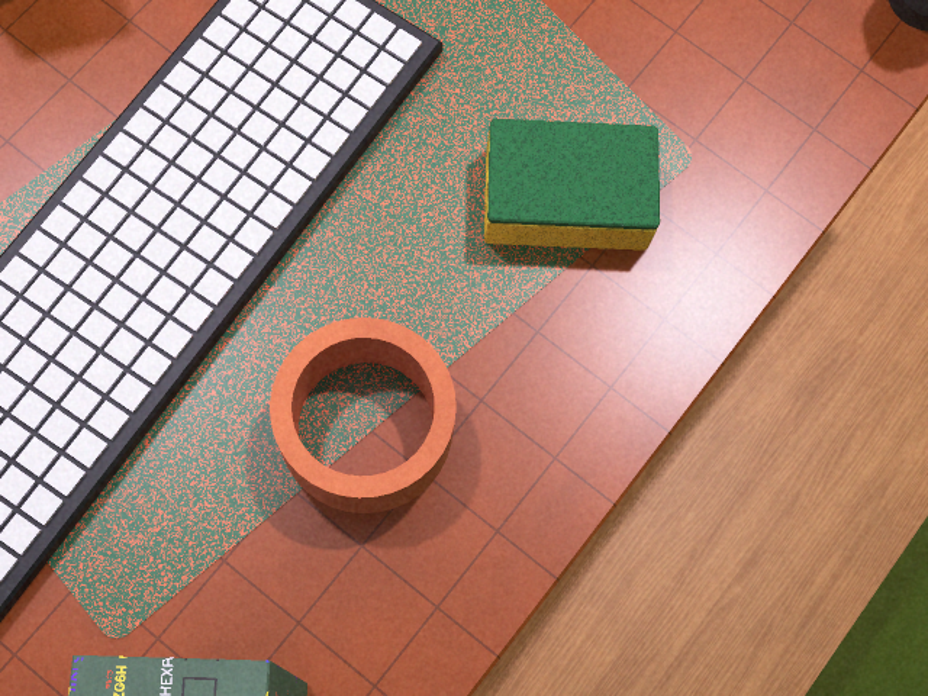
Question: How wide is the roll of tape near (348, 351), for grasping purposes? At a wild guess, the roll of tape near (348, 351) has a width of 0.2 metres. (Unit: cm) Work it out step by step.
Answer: Distance ≈ 68.5 cm
Edge pixels: (270, 415), (454, 415)
Apparent size = 454 - 270 = 184 px
Focal length ≈ 1290 px
Actual size = distance · apparent size / focal length = 68.5 · 184 / 1290 = 9.8 cm
